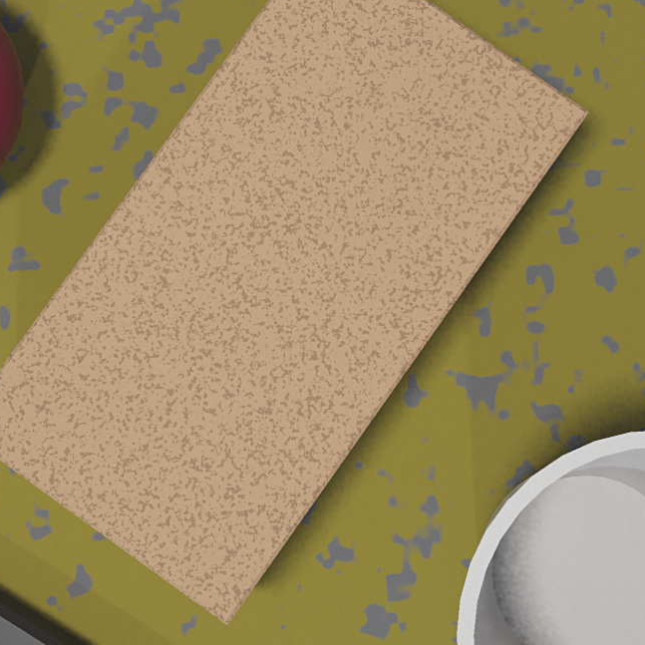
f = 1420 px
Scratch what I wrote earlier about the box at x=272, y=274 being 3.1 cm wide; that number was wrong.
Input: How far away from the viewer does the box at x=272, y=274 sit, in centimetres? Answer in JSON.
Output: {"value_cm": 30.1}
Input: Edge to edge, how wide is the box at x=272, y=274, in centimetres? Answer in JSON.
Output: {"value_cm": 7}
